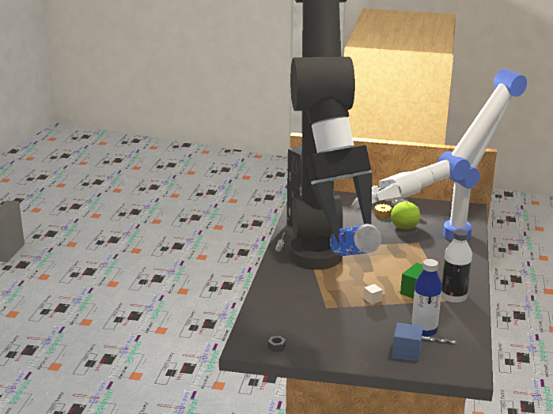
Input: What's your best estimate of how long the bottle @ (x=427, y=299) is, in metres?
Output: 0.17 metres
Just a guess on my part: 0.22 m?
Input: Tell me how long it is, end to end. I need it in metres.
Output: 0.17 metres
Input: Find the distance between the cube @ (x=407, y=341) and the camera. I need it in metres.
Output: 1.83 metres
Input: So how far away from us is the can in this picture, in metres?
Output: 1.65 metres
